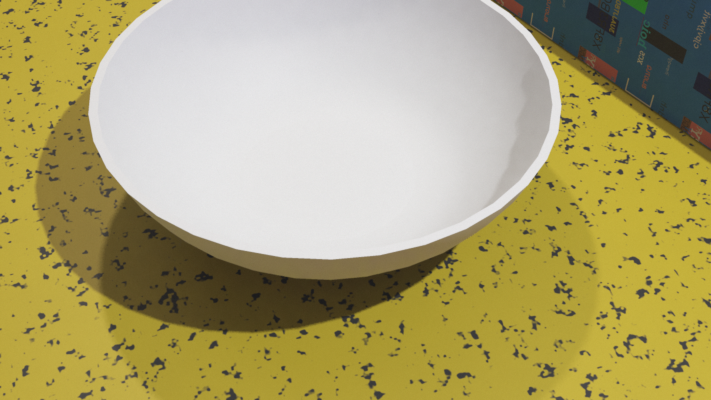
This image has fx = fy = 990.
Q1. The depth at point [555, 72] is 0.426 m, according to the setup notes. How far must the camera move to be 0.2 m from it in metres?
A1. 0.226 m

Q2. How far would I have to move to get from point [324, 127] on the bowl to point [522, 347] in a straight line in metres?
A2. 0.124 m

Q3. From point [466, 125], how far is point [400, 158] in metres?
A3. 0.028 m

